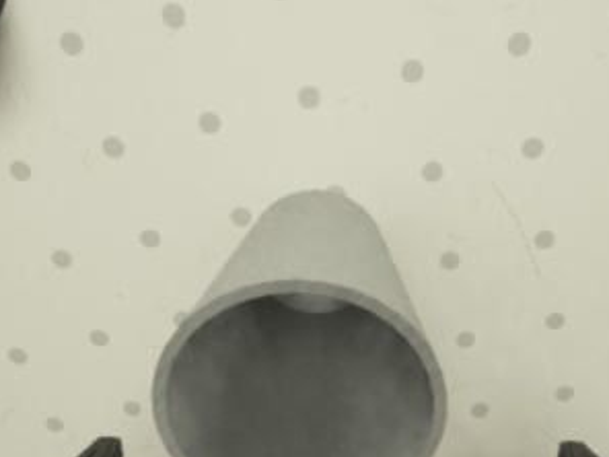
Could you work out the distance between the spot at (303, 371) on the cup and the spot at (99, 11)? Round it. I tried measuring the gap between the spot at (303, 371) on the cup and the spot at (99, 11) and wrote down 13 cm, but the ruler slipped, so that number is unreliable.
12 cm
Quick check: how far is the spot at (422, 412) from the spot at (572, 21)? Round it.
12 cm
